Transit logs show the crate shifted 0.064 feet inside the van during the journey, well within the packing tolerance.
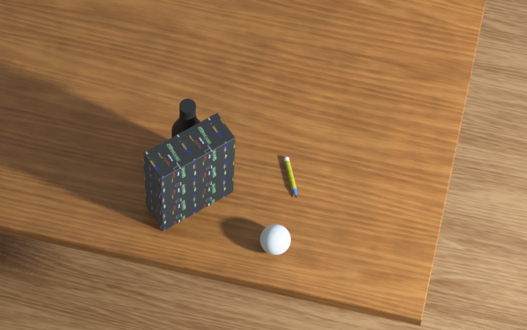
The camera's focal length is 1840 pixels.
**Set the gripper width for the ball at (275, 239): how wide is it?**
0.2 feet.

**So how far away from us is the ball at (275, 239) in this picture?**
11.1 feet.

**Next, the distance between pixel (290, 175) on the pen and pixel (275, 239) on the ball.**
0.5 feet.

